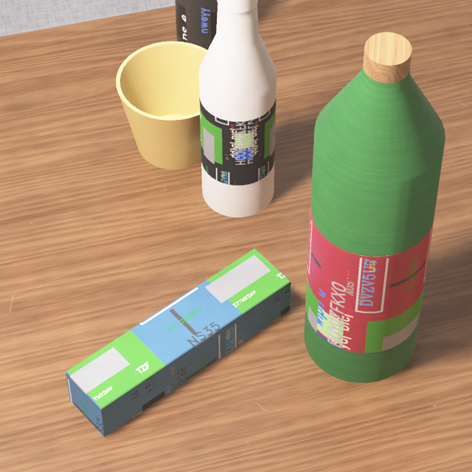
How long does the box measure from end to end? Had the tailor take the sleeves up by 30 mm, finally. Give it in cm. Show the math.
Distance ≈ 121.1 cm
Edges: (78, 408), (279, 271)
Span in the image = √((279 − 78)² + (408 − 271)²) = 243 px
Focal length ≈ 1600 px
Real span = distance × span in the image ÷ focal length = 121.1 × 243 ÷ 1600 = 18.4 cm
